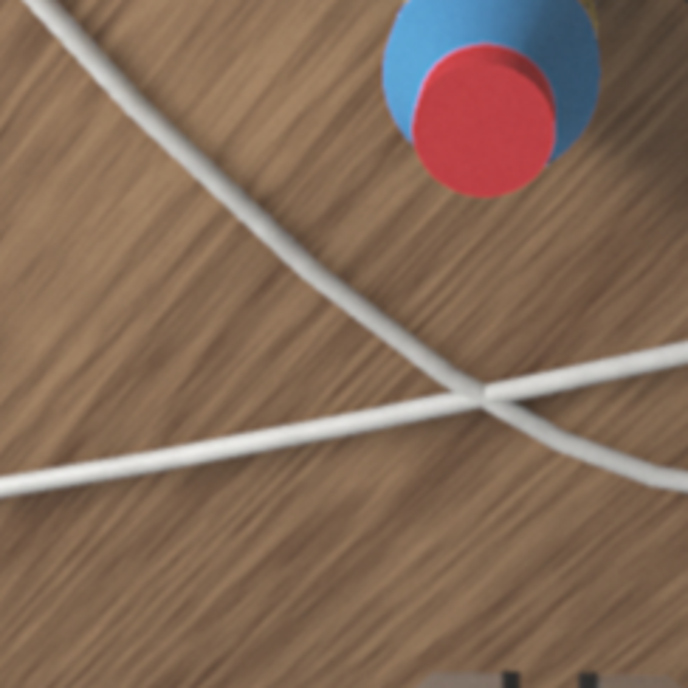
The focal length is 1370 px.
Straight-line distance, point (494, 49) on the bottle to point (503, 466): 205 millimeters.
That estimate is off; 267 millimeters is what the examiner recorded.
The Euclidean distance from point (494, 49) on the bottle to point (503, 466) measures 267 millimeters.
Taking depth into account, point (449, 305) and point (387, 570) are 142 millimeters apart.
